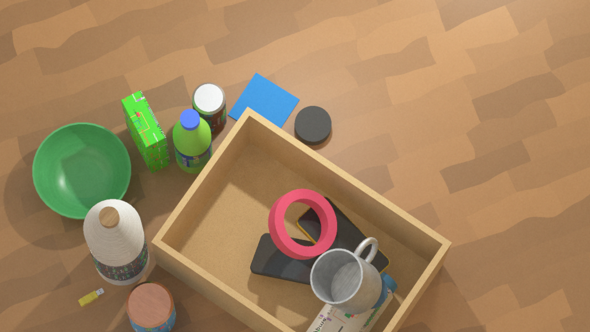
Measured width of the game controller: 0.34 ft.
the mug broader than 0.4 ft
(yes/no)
no

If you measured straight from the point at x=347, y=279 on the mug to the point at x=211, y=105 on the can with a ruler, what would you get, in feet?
approximately 1.1 ft

